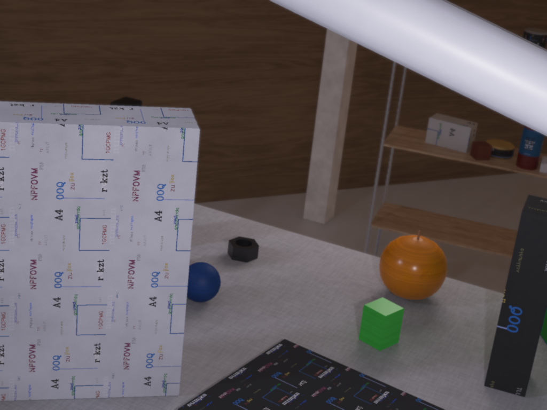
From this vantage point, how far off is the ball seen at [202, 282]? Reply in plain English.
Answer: The ball seen at [202, 282] is at a depth of 1.03 m.
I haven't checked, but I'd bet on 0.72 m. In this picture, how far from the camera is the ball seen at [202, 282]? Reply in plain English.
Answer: The ball seen at [202, 282] sits 1.03 m from the camera.
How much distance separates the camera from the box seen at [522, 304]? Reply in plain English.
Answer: The z-distance from the camera to the box seen at [522, 304] is 0.915 m.
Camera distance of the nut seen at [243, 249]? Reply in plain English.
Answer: The nut seen at [243, 249] is at a depth of 1.15 m.
